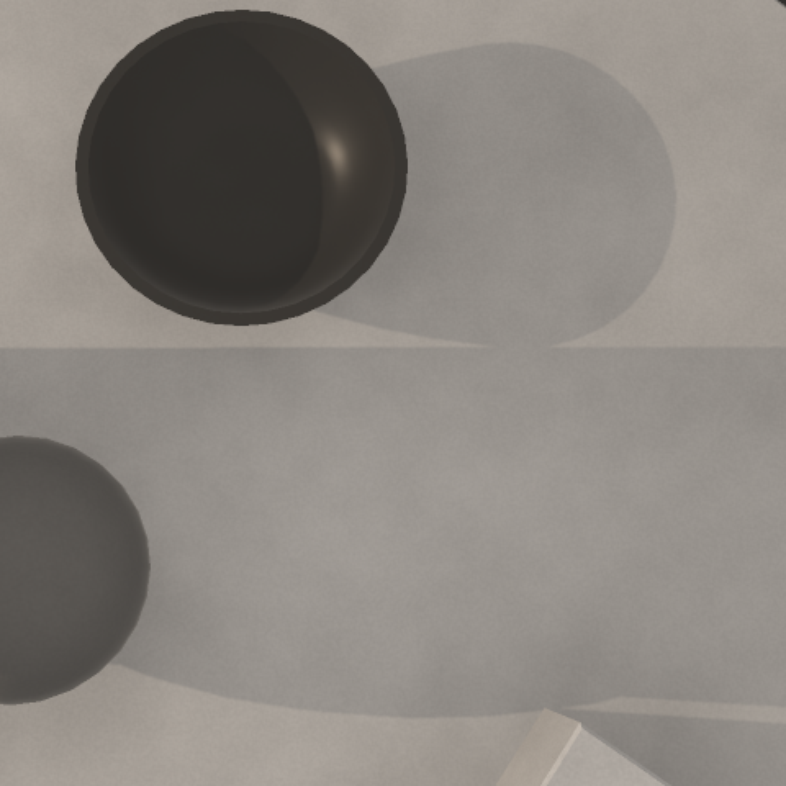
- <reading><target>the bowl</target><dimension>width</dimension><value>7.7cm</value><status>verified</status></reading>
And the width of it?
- 7.7cm
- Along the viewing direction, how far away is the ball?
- approximately 22cm
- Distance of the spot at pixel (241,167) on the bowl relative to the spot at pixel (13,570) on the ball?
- approximately 12.2cm
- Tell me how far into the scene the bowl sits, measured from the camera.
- approximately 28.9cm
